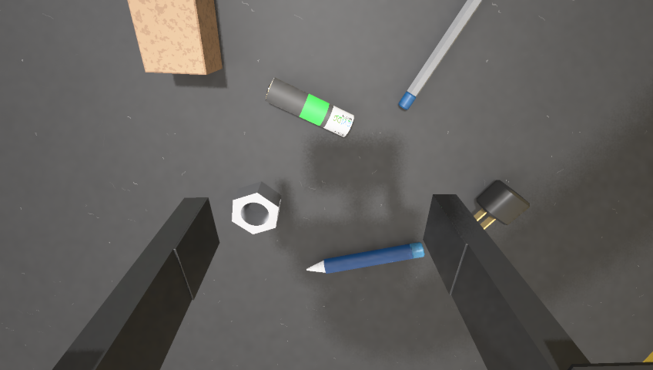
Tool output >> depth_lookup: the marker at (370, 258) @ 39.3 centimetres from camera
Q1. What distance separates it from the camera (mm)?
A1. 393

